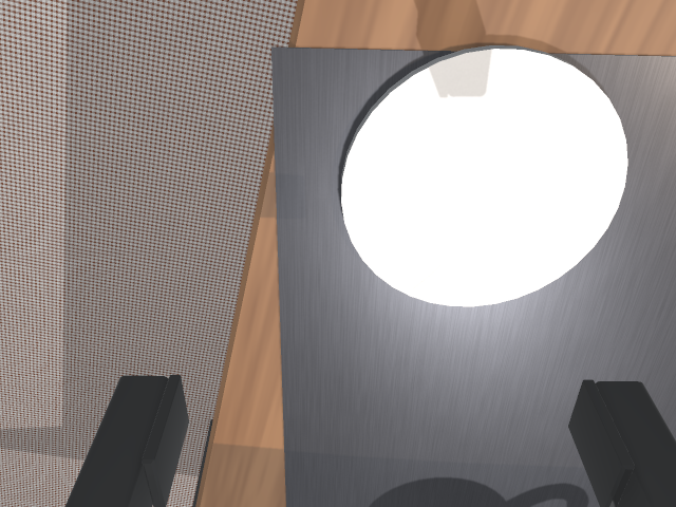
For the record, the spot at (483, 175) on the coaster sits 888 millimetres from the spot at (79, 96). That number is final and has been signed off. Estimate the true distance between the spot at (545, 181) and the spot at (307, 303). Approximately 76 millimetres.
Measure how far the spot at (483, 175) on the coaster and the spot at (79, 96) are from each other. 888 millimetres.
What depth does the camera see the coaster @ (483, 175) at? Approximately 155 millimetres.
